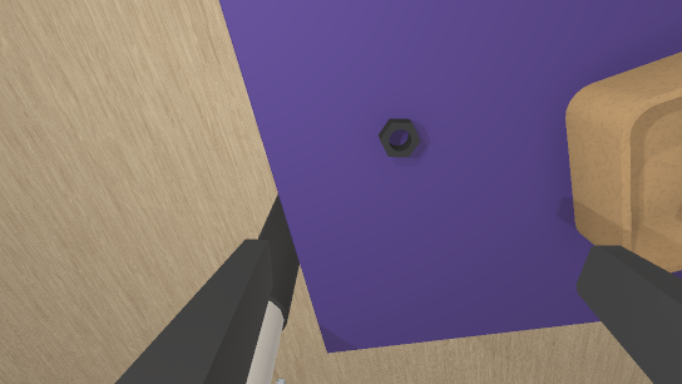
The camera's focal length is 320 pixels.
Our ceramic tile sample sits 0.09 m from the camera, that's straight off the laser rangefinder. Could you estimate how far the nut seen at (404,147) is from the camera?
0.362 m or so.

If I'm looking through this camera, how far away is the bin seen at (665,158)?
It's roughly 0.372 m from the lens.

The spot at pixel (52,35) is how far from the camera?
The spot at pixel (52,35) sits about 1.14 m away.

